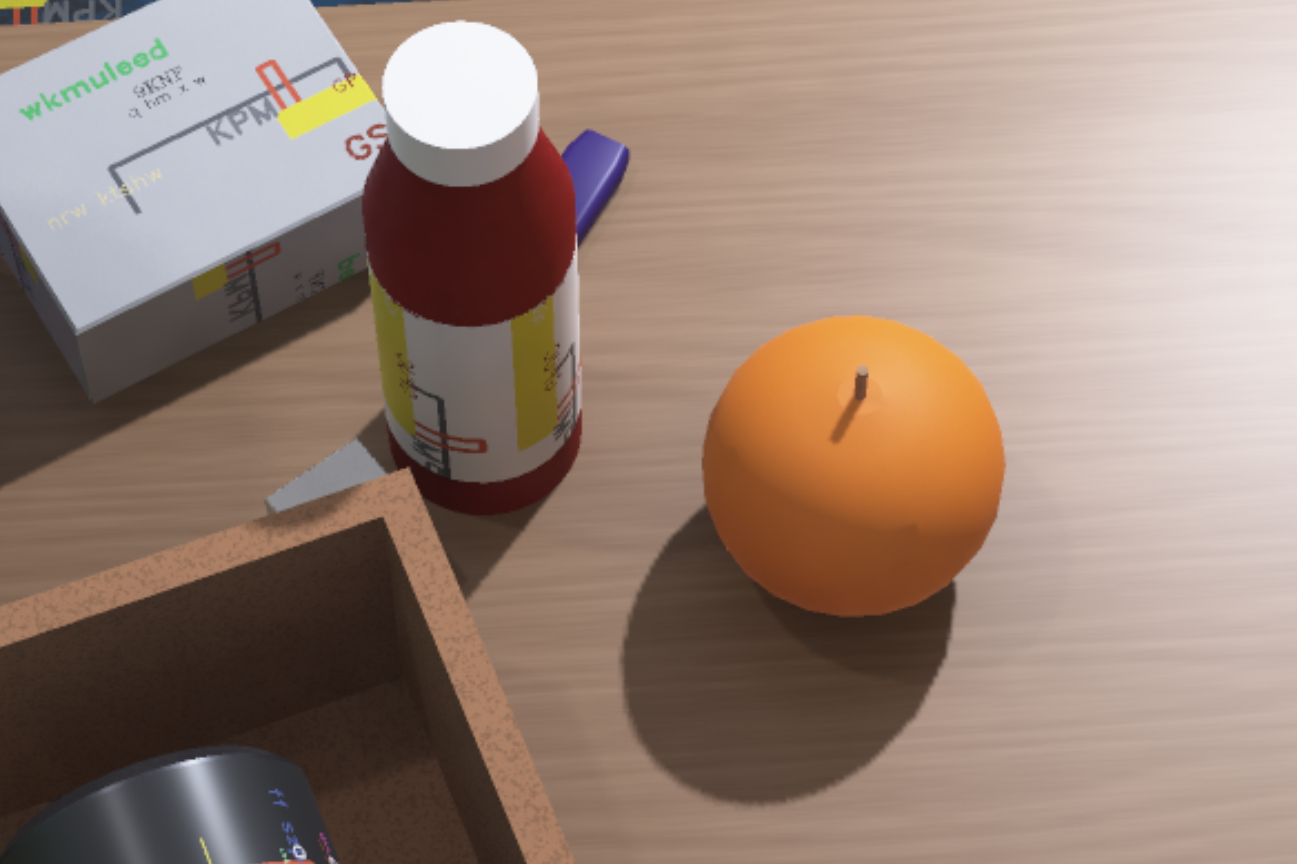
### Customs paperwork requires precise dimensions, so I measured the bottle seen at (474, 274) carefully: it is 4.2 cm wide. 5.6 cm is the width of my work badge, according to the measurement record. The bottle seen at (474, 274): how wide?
4.2 cm

